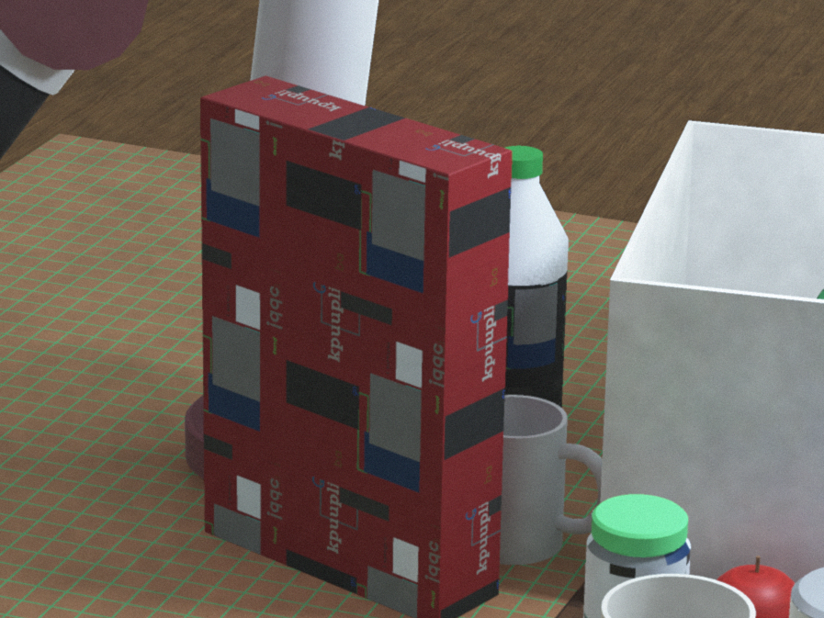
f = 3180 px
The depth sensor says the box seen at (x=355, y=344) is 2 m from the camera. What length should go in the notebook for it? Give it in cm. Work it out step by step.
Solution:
Distance from the camera ≈ 200.0 cm (as stated)
Opposite edges: (342, 587), (357, 103)
Apparent size = √((357 - 342)² + (587 - 103)²) = 484 px
Actual size = distance from the camera × apparent size / focal length = 200.0 × 484 / 3180 = 30.4 cm
